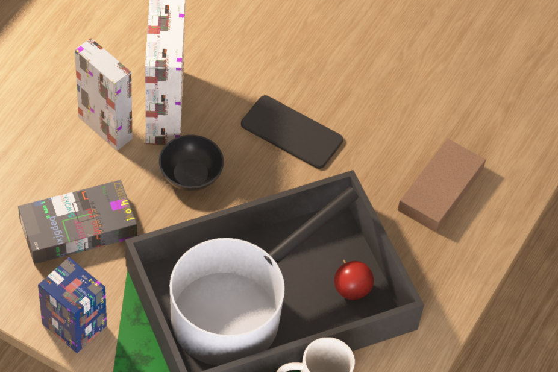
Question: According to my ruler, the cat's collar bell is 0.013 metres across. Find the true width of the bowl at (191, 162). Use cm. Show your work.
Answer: Depth ≈ 274.0 cm
Edge pixels: (159, 163), (223, 163)
Size in the image = 223 - 159 = 64 px
Focal length ≈ 1700 px
True size = depth × size in the image / focal length = 274.0 × 64 / 1700 = 10.3 cm
